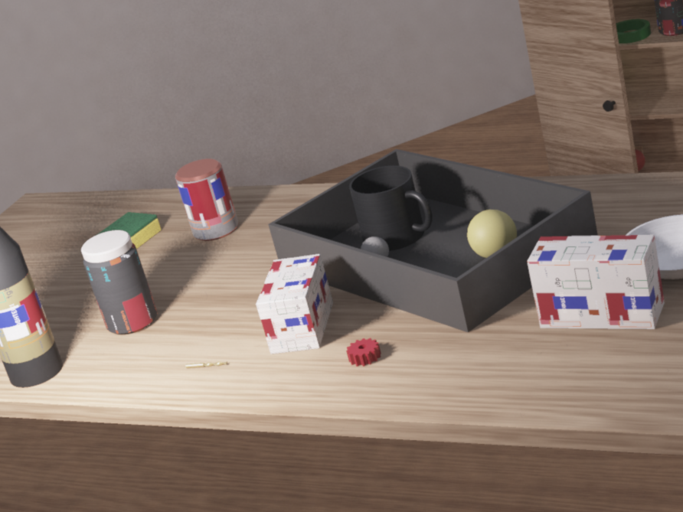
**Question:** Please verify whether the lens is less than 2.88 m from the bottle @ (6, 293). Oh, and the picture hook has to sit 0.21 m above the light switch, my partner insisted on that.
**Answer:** yes

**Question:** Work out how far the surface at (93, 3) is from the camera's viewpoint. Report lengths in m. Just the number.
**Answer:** 4.19

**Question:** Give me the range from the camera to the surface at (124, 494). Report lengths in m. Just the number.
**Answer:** 3.27

